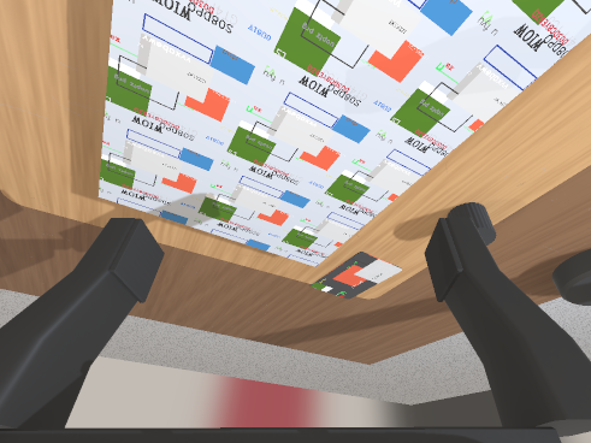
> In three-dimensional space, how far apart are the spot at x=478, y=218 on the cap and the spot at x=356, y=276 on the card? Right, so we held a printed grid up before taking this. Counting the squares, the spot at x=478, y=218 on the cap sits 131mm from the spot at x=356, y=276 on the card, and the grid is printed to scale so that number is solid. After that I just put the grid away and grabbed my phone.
131mm
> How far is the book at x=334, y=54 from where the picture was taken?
118mm
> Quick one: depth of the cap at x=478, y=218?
199mm
